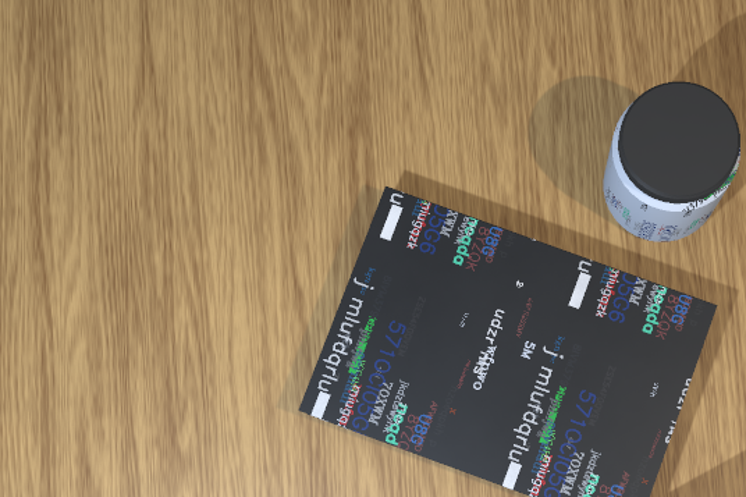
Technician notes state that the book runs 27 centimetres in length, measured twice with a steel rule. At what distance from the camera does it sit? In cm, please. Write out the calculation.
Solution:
Actual span: about 27.0 cm (your figure)
Edge pixels: (343, 299), (675, 419)
Span in the image = sqrt((675 - 343)^2 + (419 - 299)^2) = 353 px
Focal length: about 1150 px
Distance = focal length * actual span / span in the image = 1150 * 27.0 / 353 = 88.0 cm
